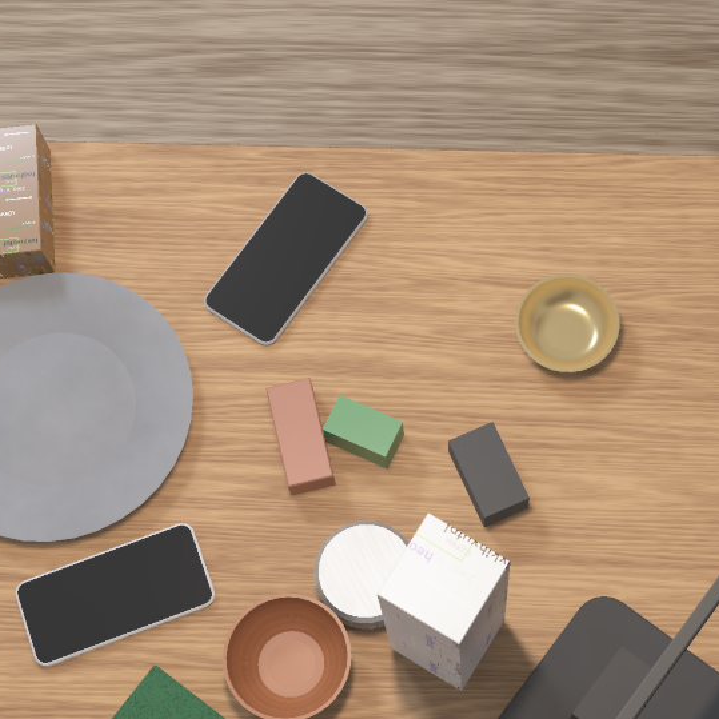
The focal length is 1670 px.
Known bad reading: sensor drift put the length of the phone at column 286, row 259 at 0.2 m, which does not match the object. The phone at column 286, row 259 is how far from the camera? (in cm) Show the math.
Actual span ≈ 15.7 cm
Edge pixels: (234, 327), (338, 189)
Span in pixels = √((338 − 234)² + (327 − 189)²) = 173 px
Distance from the camera = focal length × actual span ÷ span in pixels = 1670 × 15.7 ÷ 173 = 151.6 cm
